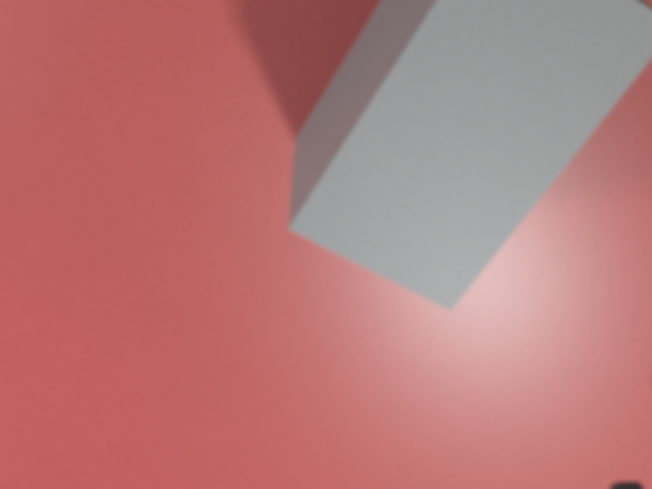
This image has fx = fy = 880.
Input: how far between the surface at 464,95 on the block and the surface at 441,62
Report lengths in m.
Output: 0.01 m
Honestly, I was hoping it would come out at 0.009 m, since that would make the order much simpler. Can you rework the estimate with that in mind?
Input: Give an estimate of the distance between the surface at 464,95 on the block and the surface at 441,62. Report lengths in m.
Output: 0.01 m
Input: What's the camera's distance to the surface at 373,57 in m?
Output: 0.224 m
